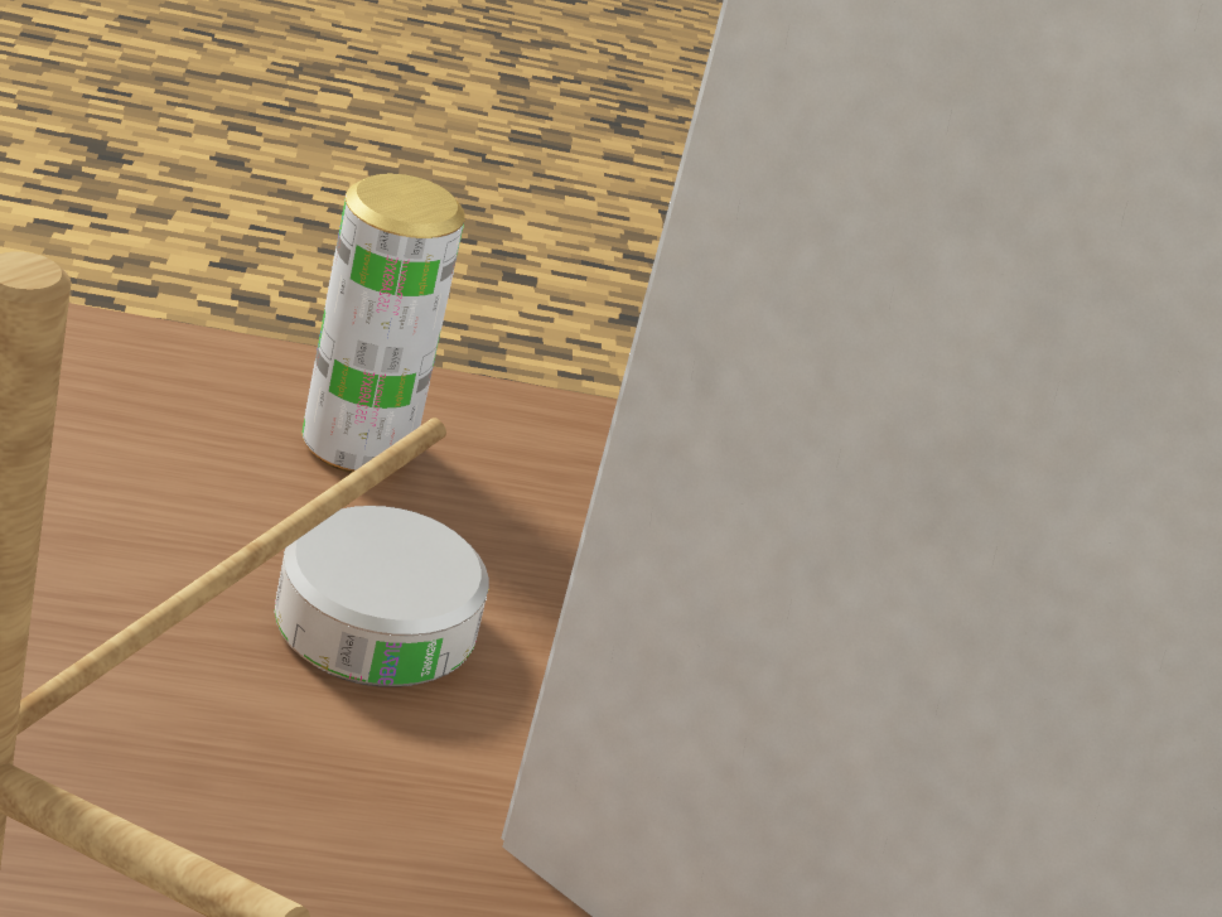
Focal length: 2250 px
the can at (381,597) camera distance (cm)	90.8
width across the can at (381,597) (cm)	8.2
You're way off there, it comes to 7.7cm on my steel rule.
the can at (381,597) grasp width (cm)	7.7
